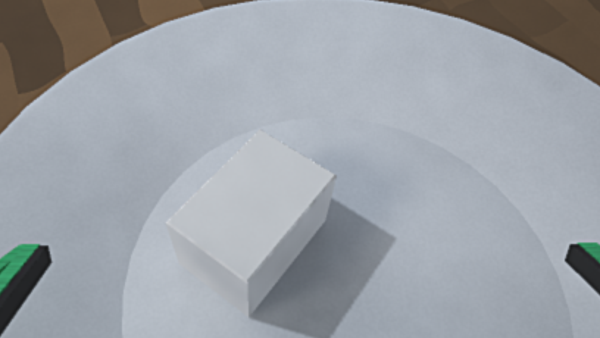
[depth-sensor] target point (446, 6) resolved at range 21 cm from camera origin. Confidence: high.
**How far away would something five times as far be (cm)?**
105

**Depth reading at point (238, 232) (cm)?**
10.7

